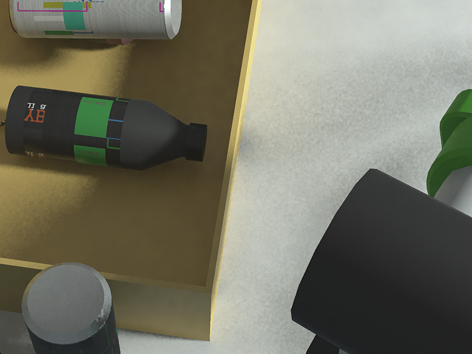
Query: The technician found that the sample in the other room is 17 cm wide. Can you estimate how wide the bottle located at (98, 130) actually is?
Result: Probably around 5.5 cm.
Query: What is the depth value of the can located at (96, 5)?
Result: Roughly 71.7 cm.
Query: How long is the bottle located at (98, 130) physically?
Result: I'd put the bottle located at (98, 130) at 15.8 cm.
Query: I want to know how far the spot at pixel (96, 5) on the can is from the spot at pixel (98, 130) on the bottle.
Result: Just about 10 cm.
